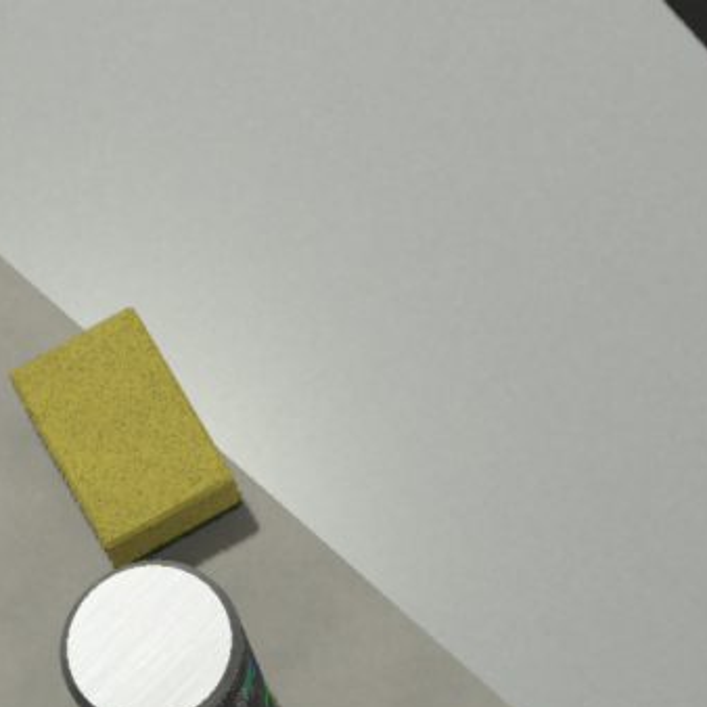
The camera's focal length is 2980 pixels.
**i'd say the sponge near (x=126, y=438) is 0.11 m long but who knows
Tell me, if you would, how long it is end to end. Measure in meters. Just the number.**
0.1

